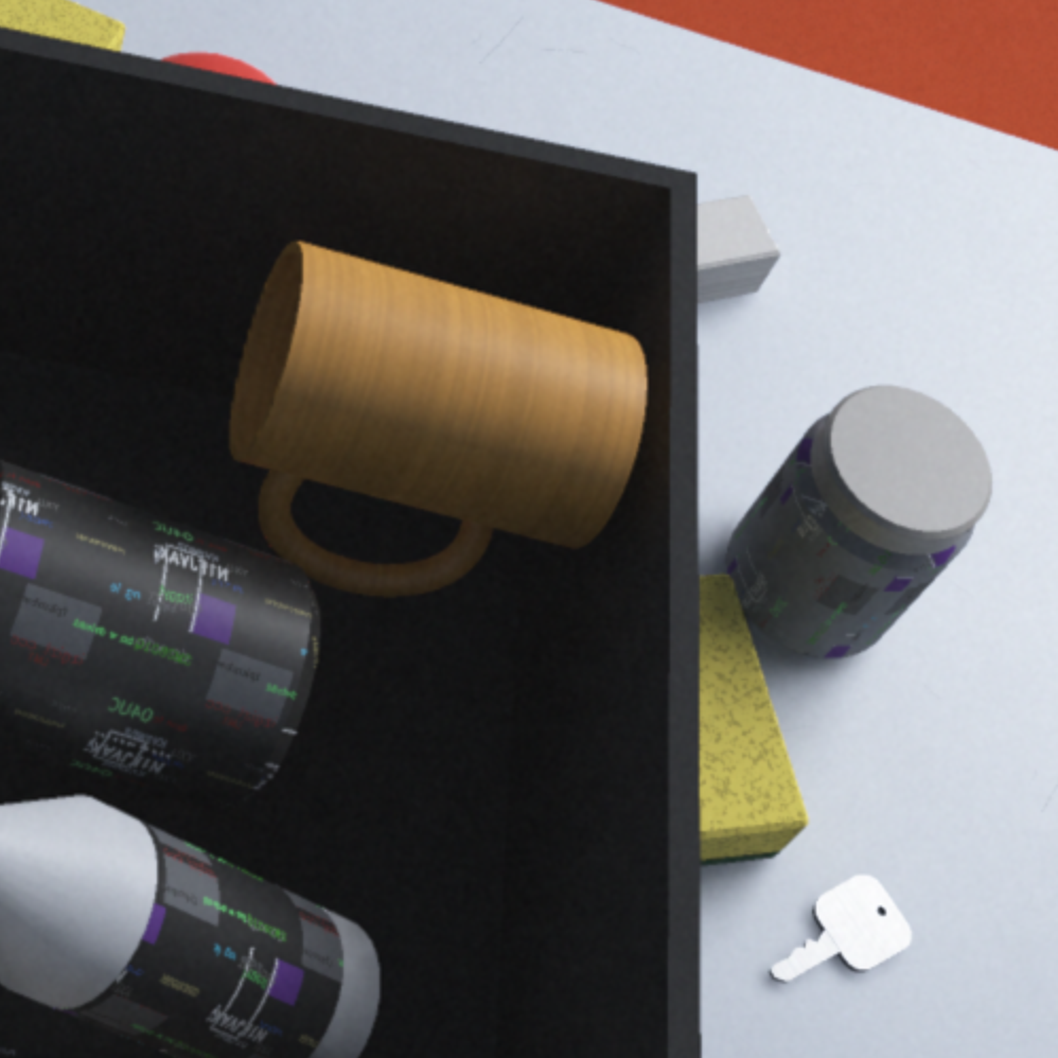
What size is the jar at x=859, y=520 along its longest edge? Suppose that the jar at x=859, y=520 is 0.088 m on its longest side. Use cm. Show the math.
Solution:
Physical size ~ 8.8 cm (as stated)
So the length is 8.8 cm.
